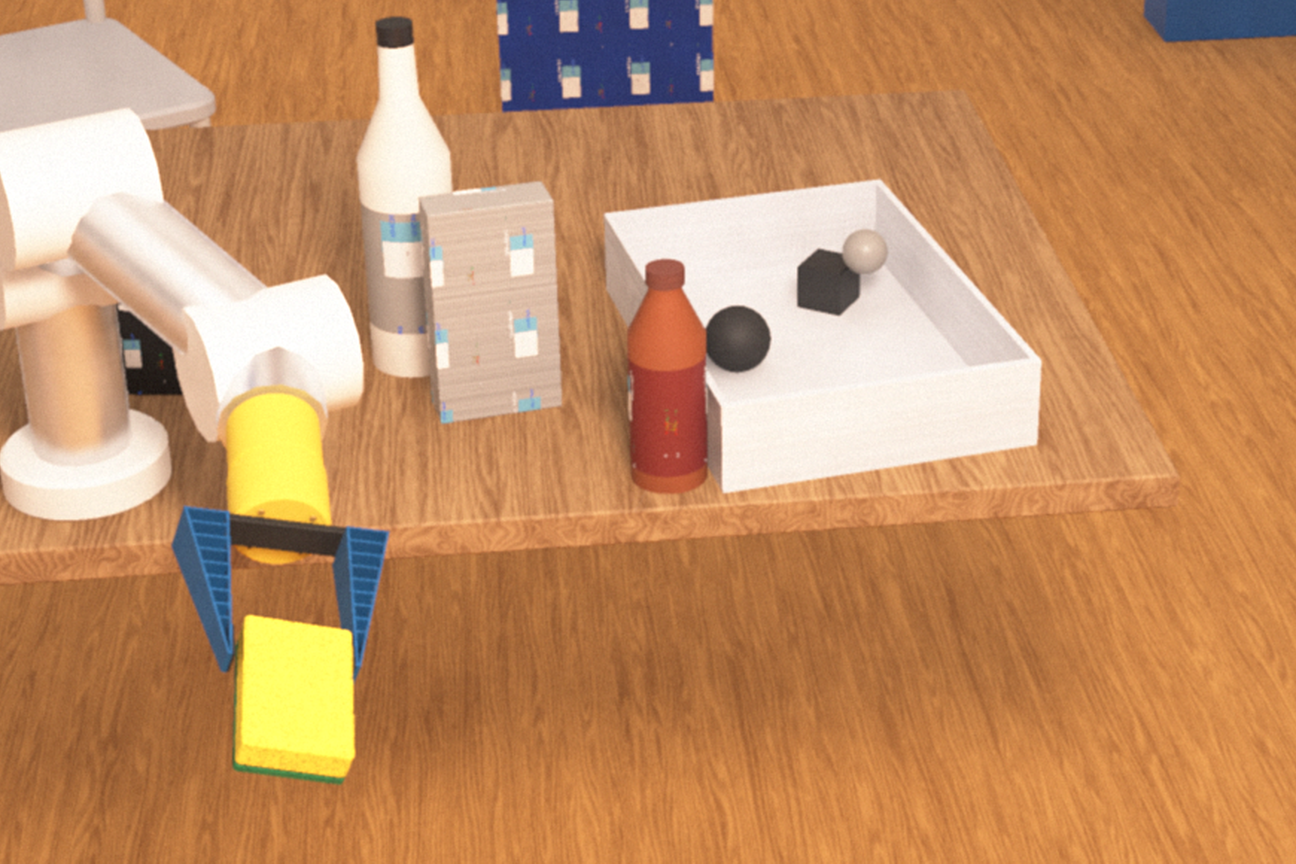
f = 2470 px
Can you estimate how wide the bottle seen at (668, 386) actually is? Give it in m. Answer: I'd estimate 0.06 meters.
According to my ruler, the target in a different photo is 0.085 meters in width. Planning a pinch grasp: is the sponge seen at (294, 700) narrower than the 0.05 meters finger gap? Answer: No
